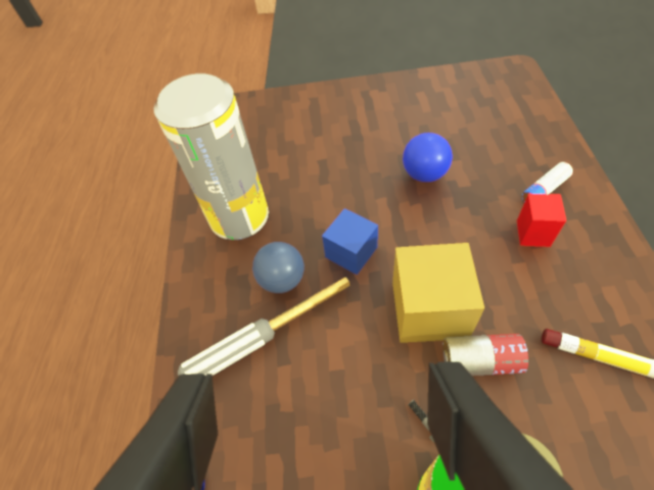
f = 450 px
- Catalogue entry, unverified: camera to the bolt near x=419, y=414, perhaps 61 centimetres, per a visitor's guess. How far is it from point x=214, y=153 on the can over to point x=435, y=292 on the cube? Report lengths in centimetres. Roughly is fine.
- 18 centimetres
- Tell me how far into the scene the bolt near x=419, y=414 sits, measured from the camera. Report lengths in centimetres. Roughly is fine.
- 30 centimetres
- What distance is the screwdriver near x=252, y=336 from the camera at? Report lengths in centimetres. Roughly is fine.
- 32 centimetres
